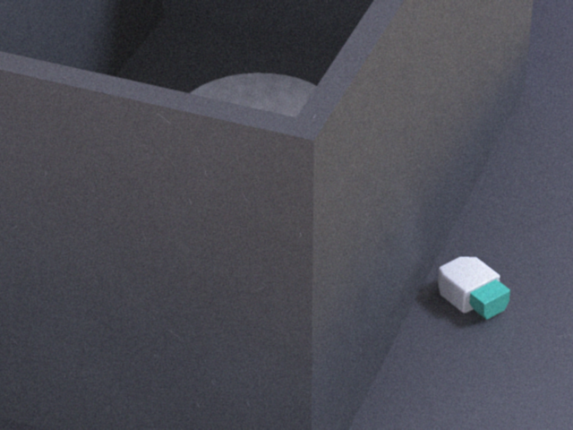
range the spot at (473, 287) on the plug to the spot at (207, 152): 203 mm
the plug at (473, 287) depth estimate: 829 mm
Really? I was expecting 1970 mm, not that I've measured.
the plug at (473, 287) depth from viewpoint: 829 mm
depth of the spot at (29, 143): 692 mm
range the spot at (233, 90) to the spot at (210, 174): 235 mm
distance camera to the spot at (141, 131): 669 mm
